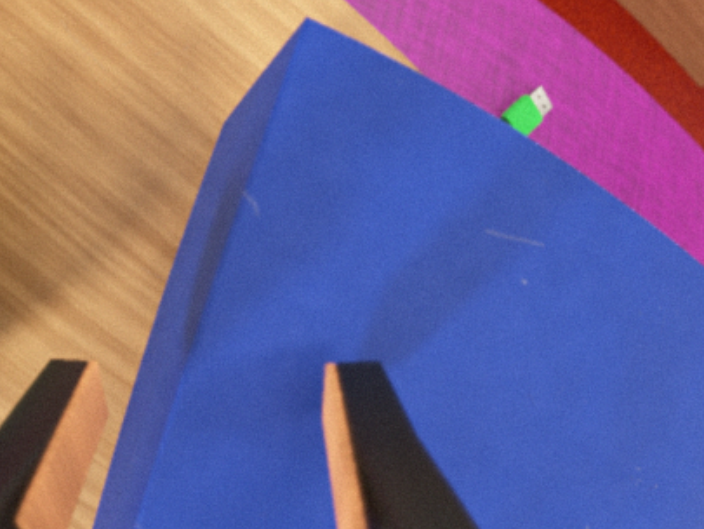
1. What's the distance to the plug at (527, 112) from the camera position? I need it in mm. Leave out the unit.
221
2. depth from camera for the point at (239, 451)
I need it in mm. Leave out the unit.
84
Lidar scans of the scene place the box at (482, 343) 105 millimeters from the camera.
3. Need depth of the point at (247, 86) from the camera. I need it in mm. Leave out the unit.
170
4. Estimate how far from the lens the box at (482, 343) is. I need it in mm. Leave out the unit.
105
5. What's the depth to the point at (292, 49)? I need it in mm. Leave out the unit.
88
